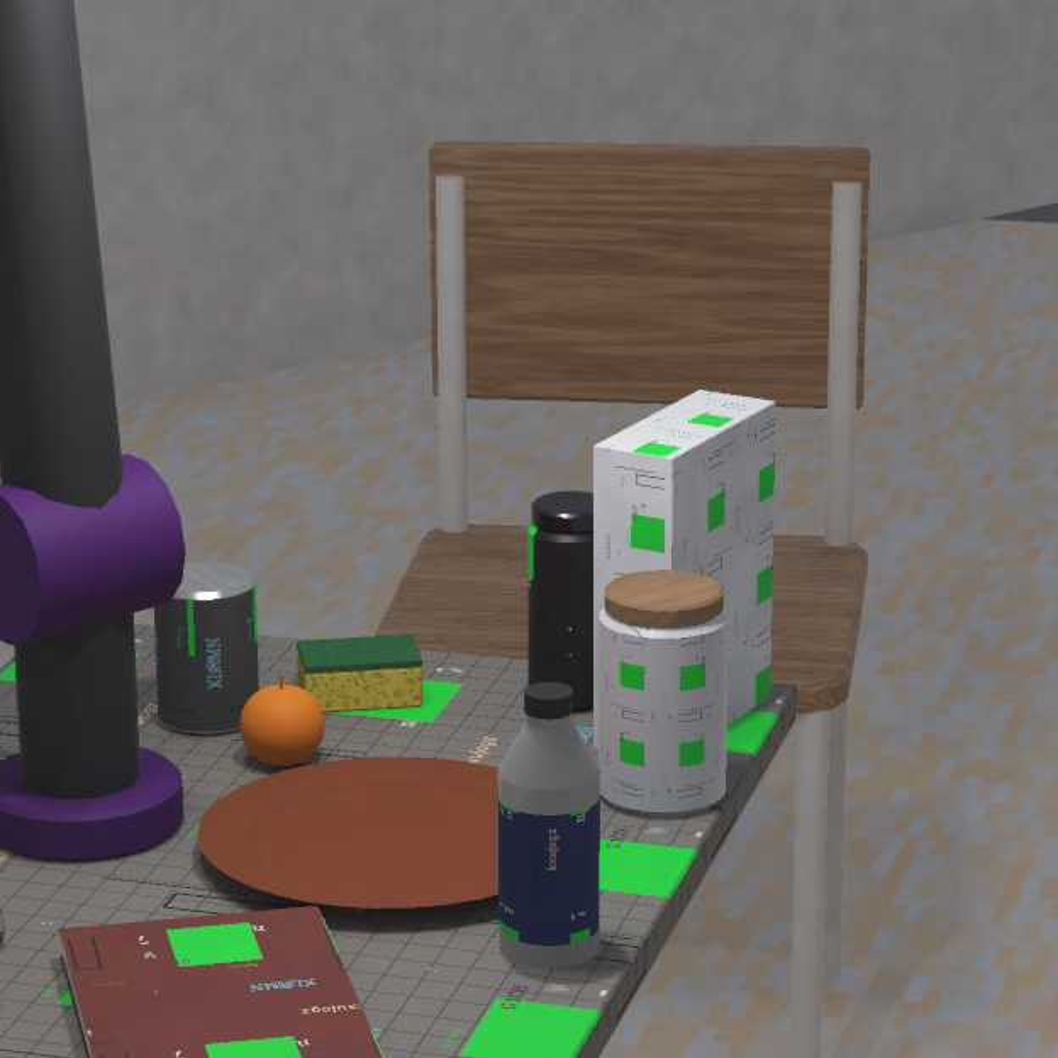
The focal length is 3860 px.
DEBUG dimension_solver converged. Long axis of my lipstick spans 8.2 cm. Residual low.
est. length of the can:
12 cm
